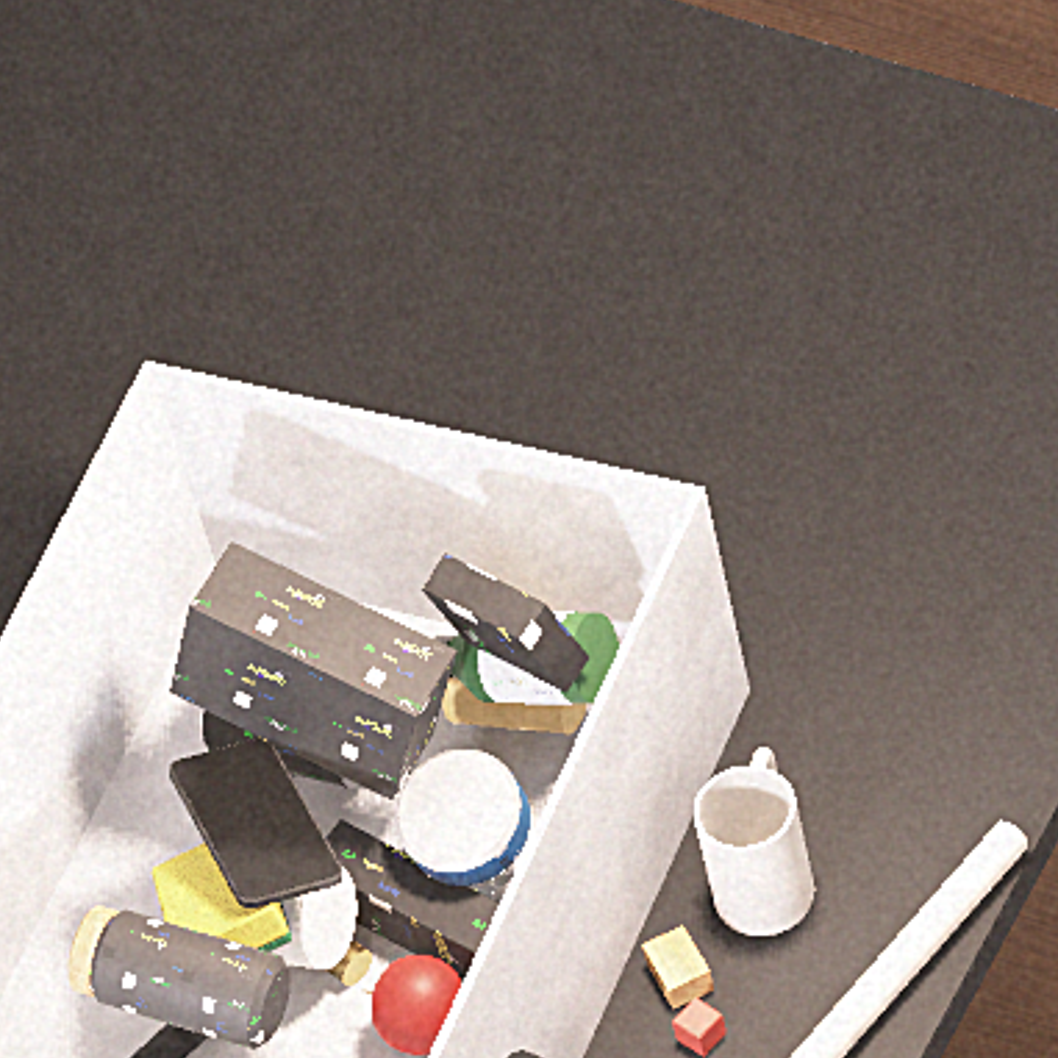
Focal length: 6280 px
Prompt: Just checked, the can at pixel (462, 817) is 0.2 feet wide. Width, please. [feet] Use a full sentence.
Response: The width of the can at pixel (462, 817) is 0.2 feet.

